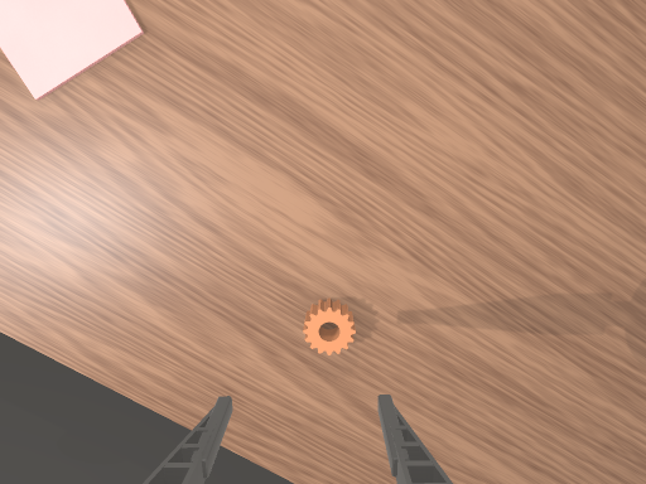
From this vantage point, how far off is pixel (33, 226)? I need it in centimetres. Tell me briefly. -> 22.3cm, roughly.
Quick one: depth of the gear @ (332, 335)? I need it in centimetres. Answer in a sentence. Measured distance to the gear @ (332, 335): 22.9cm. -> No need to estimate: it's 22.9cm.
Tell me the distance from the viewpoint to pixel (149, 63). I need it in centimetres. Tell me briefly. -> 19.9cm.
